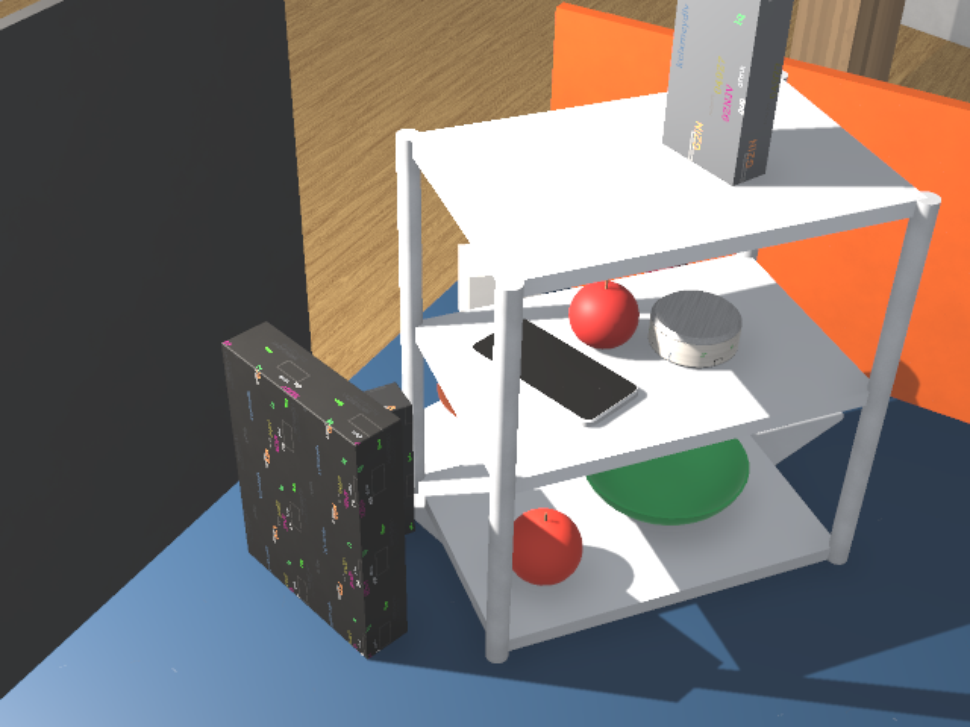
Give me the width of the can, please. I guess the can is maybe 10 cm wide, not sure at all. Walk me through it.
Depth ~ 123.8 cm
Edge pixels: (649, 324), (739, 334)
Apparent span = sqrt((739 - 649)**2 + (334 - 324)**2) = 91 px
Focal length ~ 1340 px
True span = depth * apparent span / focal length = 123.8 * 91 / 1340 = 8.4 cm
